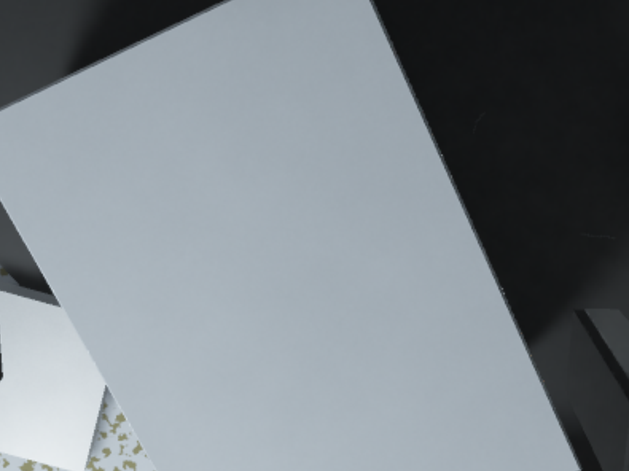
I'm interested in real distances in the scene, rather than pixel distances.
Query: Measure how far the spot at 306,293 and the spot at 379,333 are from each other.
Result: 24 millimeters.
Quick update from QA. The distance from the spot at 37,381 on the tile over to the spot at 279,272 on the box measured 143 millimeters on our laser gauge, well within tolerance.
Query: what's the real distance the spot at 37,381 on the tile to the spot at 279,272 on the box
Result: 143 millimeters.
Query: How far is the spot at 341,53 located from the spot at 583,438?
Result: 201 millimeters.
